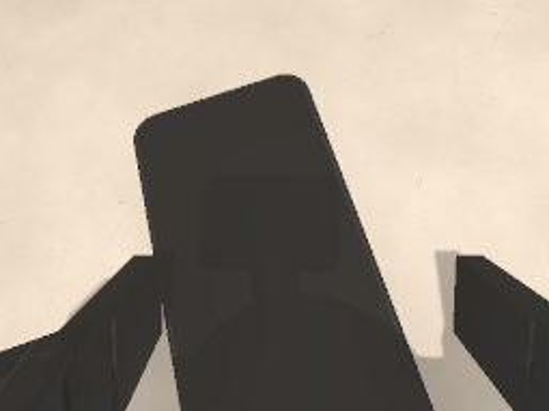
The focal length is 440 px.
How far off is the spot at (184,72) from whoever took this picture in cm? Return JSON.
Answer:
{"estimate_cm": 17.4}
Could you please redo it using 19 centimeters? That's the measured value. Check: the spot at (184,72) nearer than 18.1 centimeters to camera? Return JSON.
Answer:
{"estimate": false}
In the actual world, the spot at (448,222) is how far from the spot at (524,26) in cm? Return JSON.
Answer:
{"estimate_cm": 9.3}
